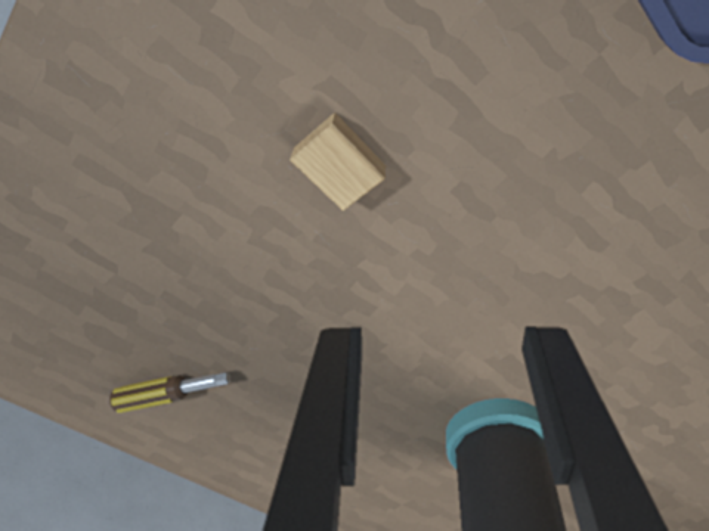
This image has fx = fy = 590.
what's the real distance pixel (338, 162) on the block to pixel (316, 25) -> Approximately 7.4 centimetres
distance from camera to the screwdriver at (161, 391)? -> Approximately 46.8 centimetres
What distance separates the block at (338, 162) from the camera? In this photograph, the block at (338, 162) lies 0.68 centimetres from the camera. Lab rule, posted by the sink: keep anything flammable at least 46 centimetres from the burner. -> It looks closer to 34.1 centimetres, so I'd double-check that 0.68 centimetres.
